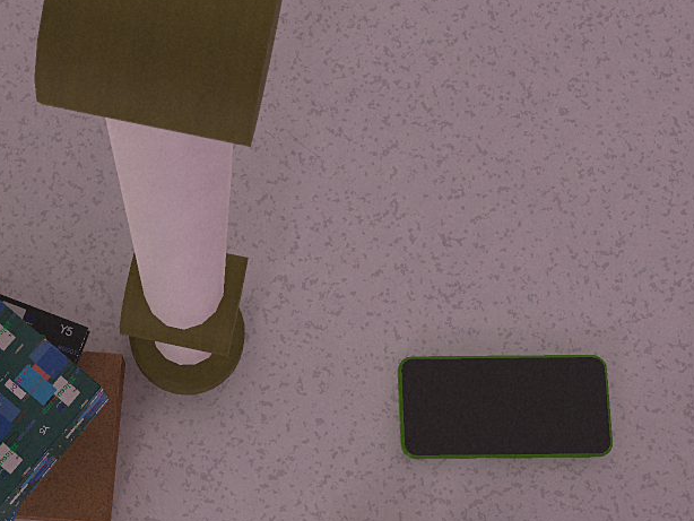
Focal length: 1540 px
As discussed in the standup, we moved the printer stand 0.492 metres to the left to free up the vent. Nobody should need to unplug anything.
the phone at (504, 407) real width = 0.068 metres.
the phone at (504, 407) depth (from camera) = 1.042 metres.
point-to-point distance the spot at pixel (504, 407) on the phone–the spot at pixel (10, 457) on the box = 0.346 metres.
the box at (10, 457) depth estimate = 0.907 metres.
